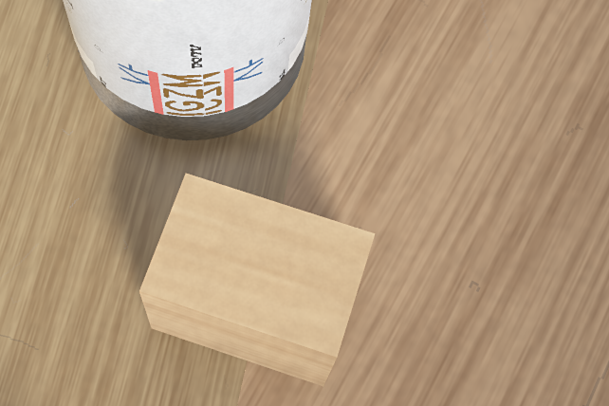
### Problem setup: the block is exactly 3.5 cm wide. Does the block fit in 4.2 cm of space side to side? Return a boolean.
true

